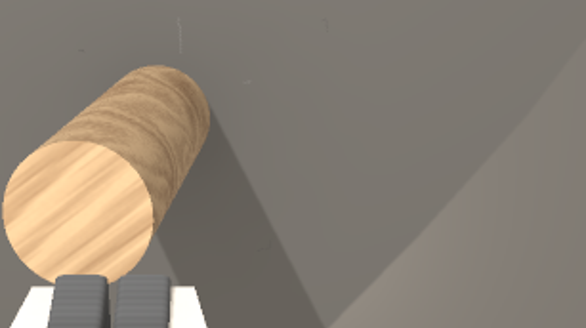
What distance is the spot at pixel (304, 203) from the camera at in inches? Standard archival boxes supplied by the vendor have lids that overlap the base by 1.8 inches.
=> Approximately 9.7 inches
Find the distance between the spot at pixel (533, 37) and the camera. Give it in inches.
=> Approximately 9.3 inches
